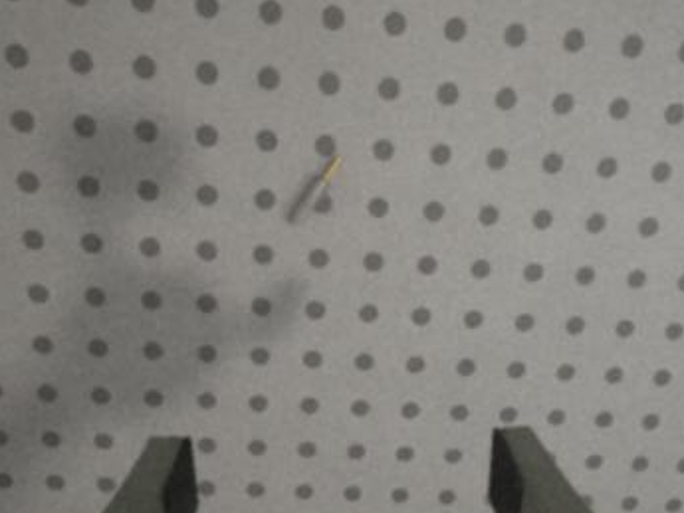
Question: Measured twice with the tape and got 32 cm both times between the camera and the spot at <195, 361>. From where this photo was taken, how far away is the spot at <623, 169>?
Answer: 30 cm

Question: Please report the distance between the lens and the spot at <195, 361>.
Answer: 32 cm

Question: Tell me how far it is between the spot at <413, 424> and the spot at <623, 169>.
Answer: 16.6 cm

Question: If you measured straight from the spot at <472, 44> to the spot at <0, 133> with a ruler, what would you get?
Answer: 21.3 cm

